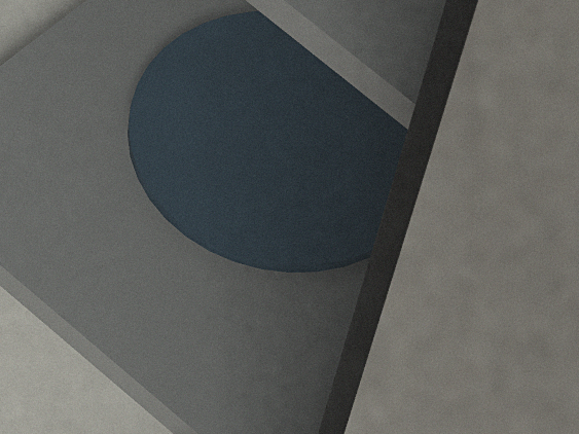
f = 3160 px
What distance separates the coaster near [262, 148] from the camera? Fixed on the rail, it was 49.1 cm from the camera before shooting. 49.1 cm
